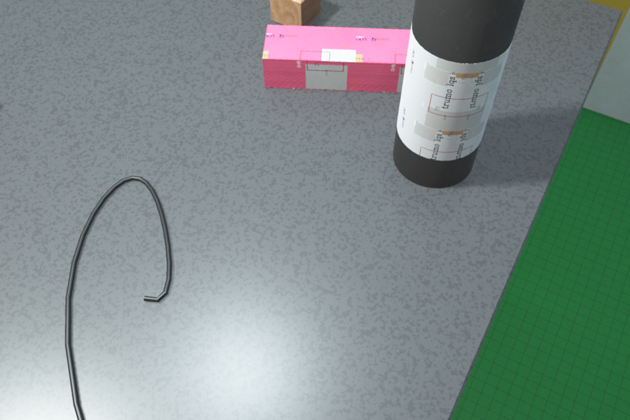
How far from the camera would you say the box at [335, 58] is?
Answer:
Roughly 626 millimeters
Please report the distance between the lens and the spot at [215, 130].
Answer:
Roughly 627 millimeters
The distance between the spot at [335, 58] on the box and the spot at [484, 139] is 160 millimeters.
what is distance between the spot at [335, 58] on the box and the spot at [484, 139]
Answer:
160 millimeters
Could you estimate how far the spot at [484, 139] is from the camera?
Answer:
Roughly 602 millimeters
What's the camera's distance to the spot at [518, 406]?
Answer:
Roughly 1346 millimeters
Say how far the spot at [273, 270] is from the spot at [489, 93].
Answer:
Roughly 218 millimeters
